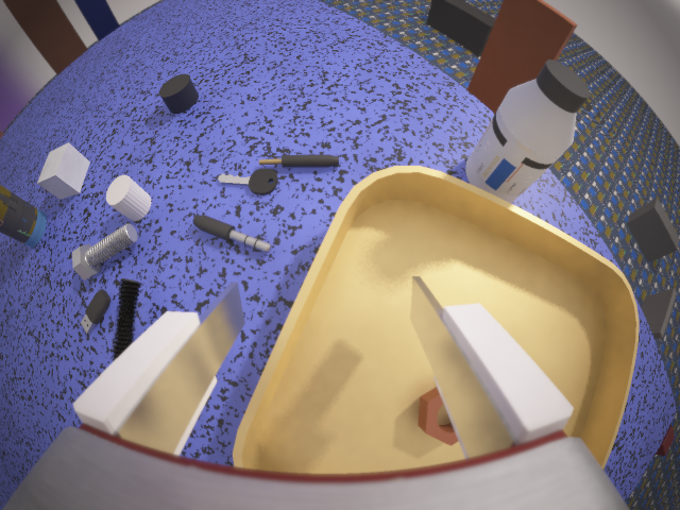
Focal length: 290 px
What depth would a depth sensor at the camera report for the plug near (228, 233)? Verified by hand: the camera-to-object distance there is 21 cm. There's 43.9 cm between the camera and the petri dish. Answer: 21 cm
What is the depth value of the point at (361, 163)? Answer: 24 cm
